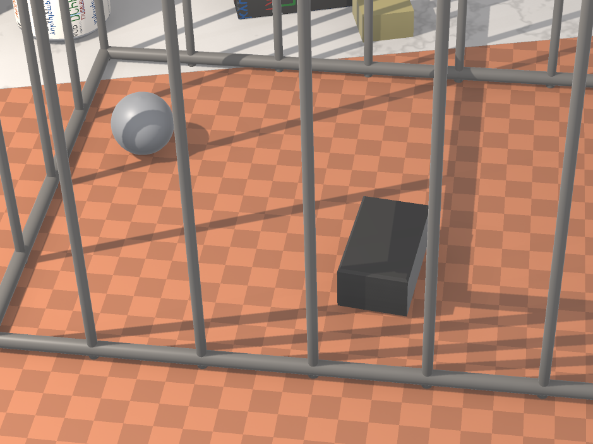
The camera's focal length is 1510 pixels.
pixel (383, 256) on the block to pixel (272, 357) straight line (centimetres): 6.8
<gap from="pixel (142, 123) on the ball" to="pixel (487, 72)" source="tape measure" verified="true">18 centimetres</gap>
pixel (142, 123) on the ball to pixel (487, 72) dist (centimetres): 18
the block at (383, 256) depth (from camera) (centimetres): 64.1
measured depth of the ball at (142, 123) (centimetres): 71.2
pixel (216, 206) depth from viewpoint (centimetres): 70.2
